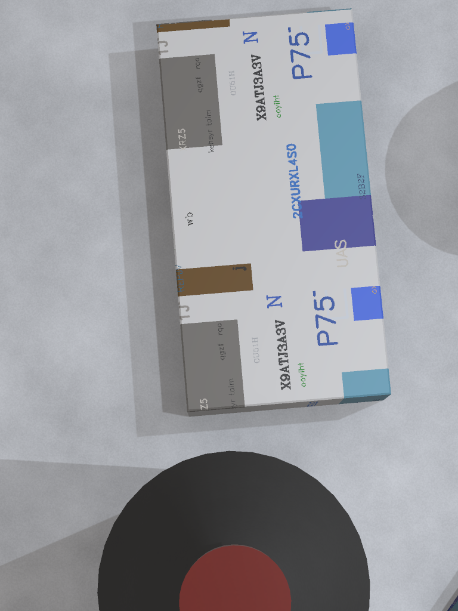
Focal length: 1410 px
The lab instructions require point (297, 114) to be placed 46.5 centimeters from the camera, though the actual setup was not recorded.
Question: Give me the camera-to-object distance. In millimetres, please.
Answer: 681 mm

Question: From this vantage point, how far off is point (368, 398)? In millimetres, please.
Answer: 674 mm

